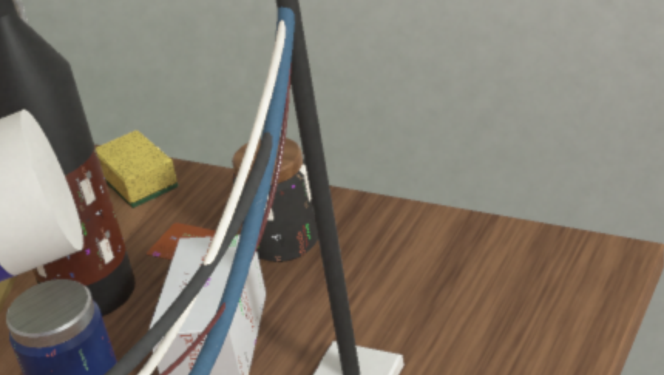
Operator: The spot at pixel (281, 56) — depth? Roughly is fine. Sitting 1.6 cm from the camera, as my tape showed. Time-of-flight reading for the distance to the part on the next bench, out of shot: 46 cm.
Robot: 1.6 cm can't be right. It looks like about 69 cm.
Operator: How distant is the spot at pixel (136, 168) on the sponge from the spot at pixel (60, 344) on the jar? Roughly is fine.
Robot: That's roughly 33 cm.
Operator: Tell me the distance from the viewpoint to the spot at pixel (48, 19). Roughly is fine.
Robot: It's 318 cm away.
